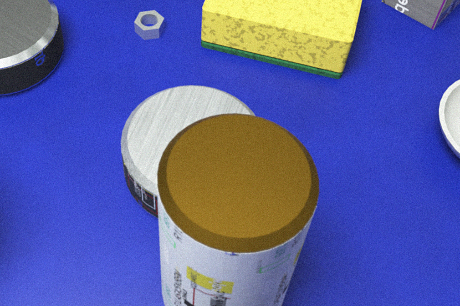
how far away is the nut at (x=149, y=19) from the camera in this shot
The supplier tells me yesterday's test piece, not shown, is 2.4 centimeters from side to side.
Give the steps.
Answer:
True size ≈ 2.2 cm
Endpoints: (134, 27), (164, 23)
Apparent size = √((164 - 134)² + (27 - 23)²) = 30 px
Focal length ≈ 640 px
Depth = focal length × true size / apparent size = 640 × 2.2 / 30 = 46.9 cm
